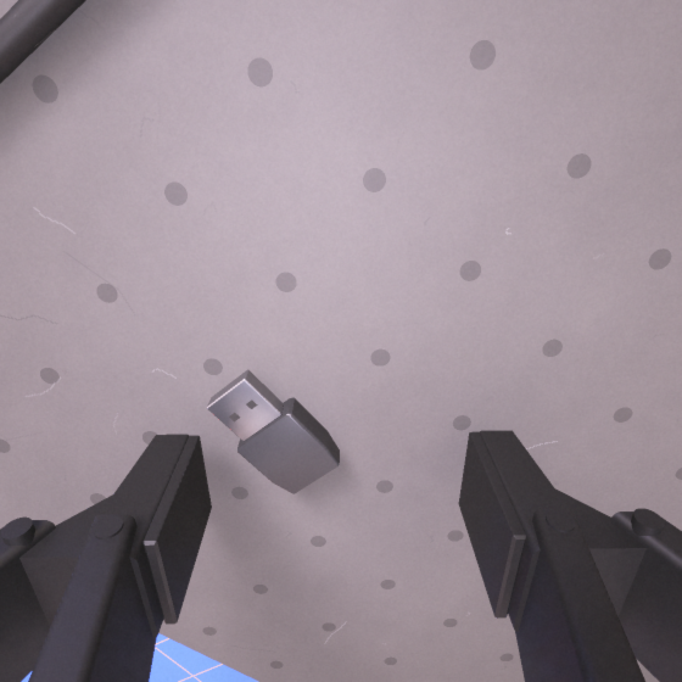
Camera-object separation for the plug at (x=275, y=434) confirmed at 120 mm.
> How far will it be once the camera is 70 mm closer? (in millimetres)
50 mm.
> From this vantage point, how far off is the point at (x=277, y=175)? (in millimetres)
~100 mm.
